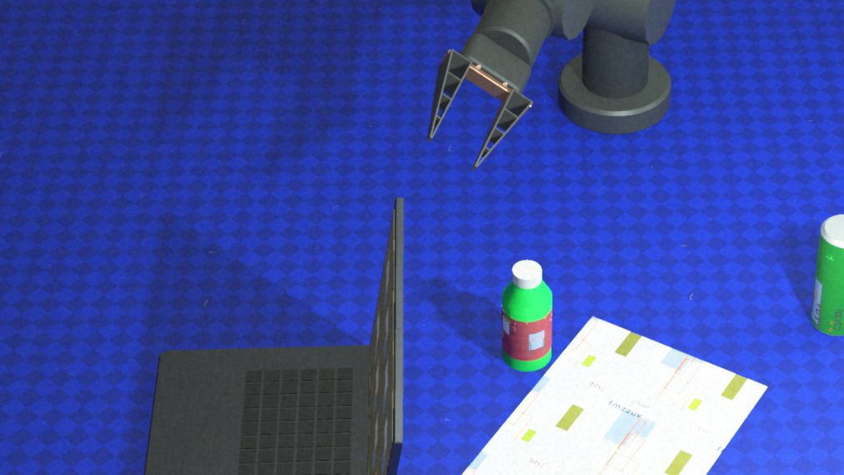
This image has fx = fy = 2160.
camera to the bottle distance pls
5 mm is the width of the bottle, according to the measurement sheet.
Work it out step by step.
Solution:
5 mm can't be right, so I'll go by the picture.
True span ≈ 5.1 cm
Opposite edges: (502, 315), (551, 315)
Span in pixels = 551 - 502 = 49 px
Distance = focal length × true span / span in pixels = 2160 × 5.1 / 49 = 224.8 cm
